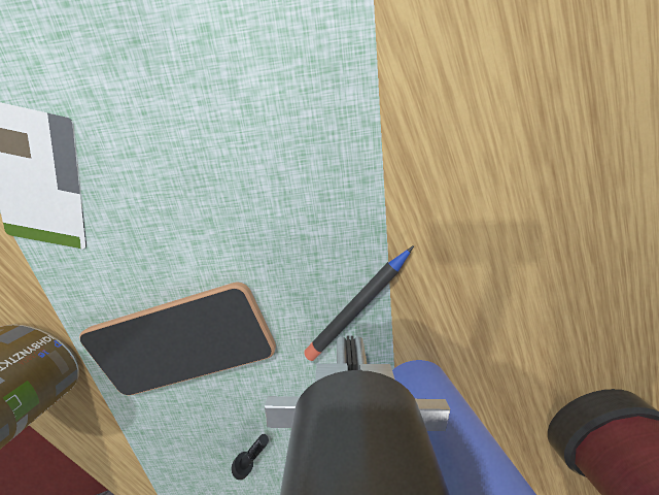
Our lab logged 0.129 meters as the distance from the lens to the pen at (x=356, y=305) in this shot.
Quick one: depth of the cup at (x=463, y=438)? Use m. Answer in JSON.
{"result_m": 0.1}

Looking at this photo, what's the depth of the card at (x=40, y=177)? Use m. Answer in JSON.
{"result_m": 0.115}

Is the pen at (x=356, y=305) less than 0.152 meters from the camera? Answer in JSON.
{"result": true}

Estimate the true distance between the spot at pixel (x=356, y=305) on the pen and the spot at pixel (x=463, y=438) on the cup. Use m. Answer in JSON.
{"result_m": 0.071}

